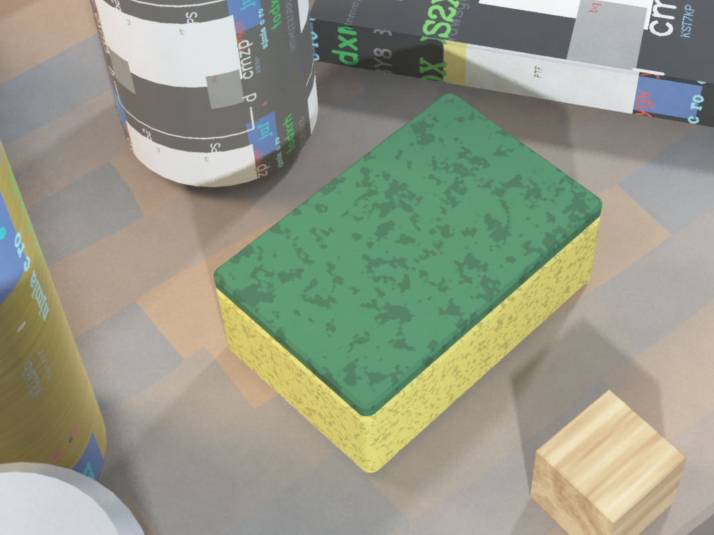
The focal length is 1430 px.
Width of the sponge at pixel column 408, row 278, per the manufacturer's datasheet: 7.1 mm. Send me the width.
It looks closer to 7.1 centimeters, so I'd double-check that 7.1 mm.

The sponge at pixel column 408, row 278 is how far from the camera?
39.2 centimeters, roughly.

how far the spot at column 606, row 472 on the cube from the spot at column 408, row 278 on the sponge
Roughly 7.5 centimeters.

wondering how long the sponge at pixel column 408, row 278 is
It comes to about 10.2 centimeters.

